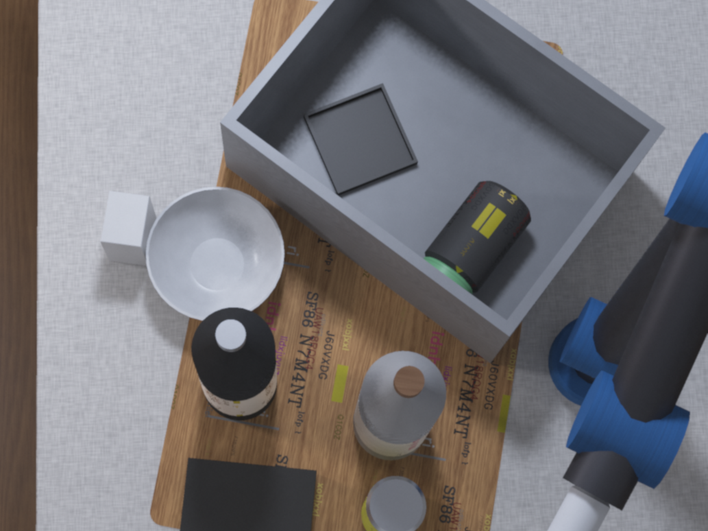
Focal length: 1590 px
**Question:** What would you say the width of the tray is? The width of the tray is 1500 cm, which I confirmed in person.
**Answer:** I think there's been a mix-up: it looks like 11 cm, not 1500 cm.

